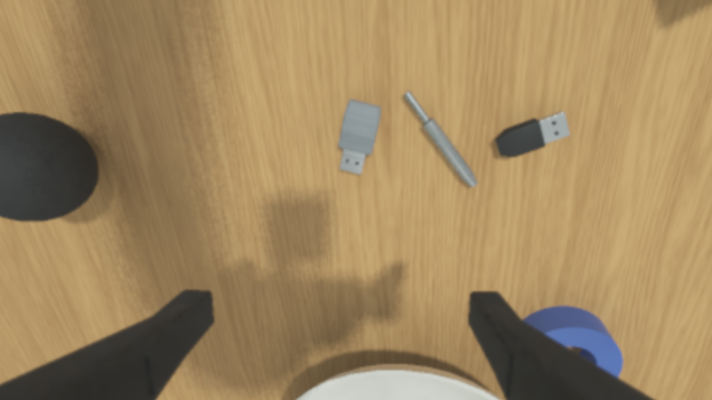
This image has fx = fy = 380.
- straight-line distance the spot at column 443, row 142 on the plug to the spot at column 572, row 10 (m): 0.078
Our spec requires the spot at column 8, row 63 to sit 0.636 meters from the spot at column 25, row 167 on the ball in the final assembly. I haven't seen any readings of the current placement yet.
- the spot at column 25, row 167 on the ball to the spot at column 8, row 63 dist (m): 0.077
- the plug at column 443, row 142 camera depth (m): 0.19
